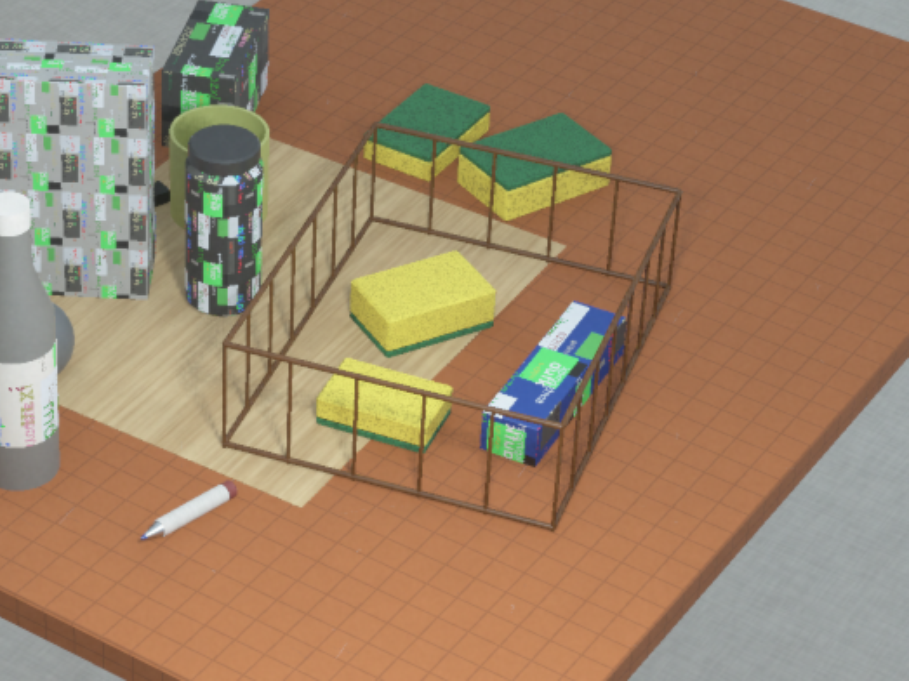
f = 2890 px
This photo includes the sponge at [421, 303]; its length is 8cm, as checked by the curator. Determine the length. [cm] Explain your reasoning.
Real size = 8.0 cm (your figure)
No estimate is needed, so the answer is 8.0 cm.
